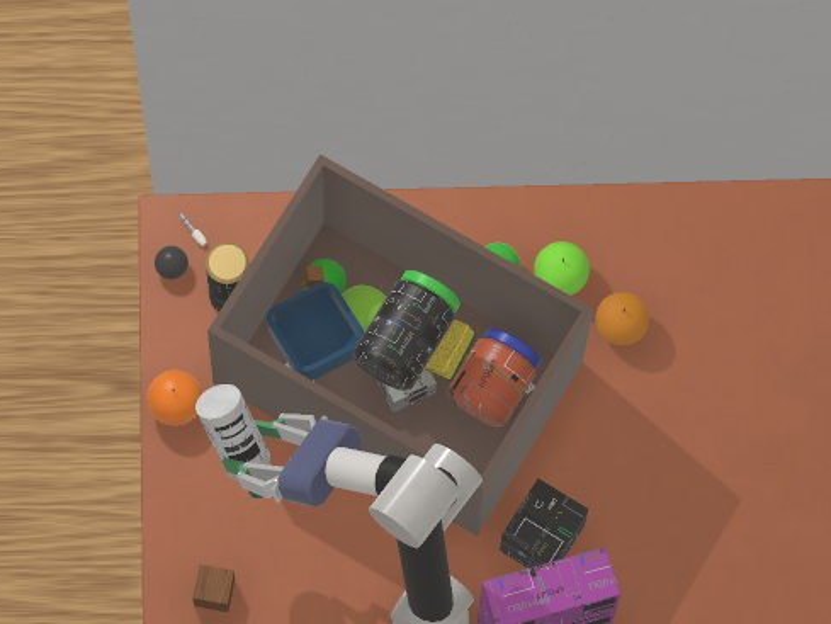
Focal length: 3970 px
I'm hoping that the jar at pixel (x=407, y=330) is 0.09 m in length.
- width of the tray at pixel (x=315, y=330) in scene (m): 0.1
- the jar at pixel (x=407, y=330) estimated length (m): 0.14
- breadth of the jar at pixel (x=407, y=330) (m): 0.08
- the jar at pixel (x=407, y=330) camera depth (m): 4.72
